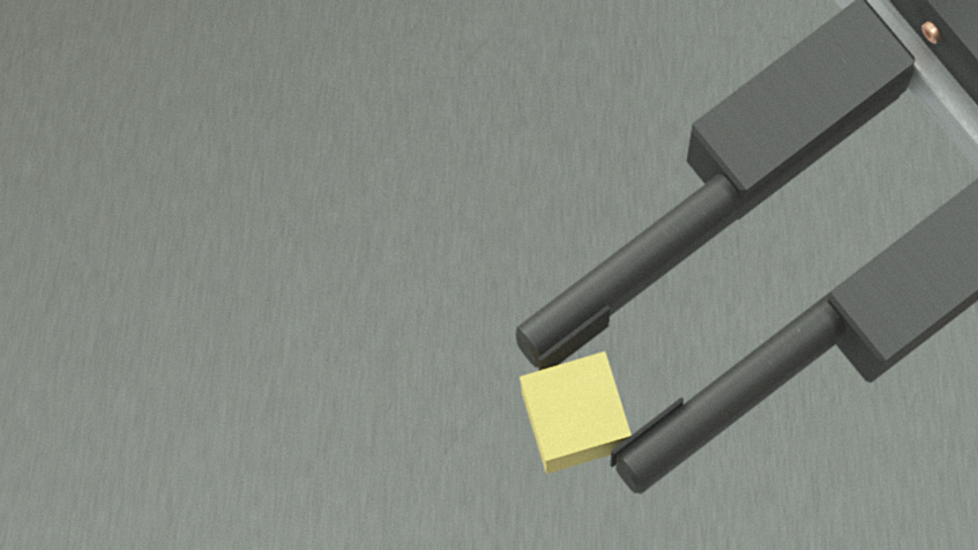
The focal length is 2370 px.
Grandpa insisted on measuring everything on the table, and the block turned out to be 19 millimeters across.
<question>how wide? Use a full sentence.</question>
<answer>The width across the block works out to 19 millimeters.</answer>
